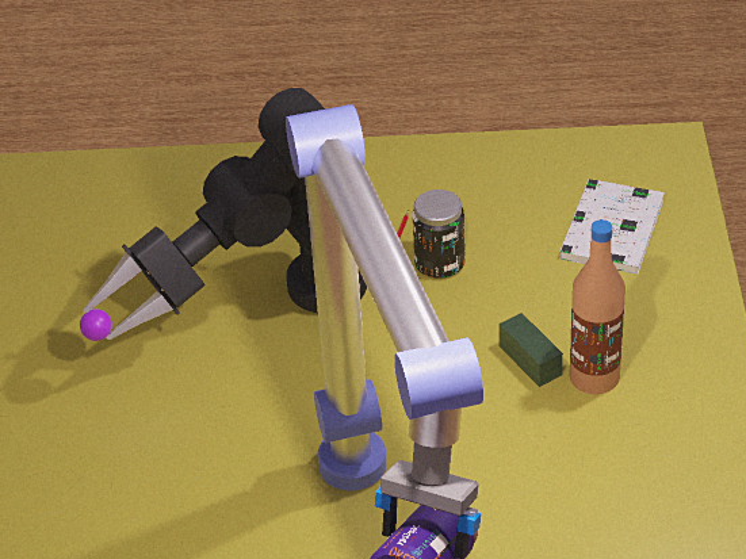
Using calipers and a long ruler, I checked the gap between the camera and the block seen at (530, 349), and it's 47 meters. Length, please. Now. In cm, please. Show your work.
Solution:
47 meters can't be right, so I'll go by the picture.
Distance ~ 274.8 cm
Edges: (503, 323), (558, 377)
Size in the image = sqrt((558 - 503)**2 + (377 - 323)**2) = 77 px
Focal length ~ 1820 px
Actual size = distance * size in the image / focal length = 274.8 * 77 / 1820 = 11.6 cm
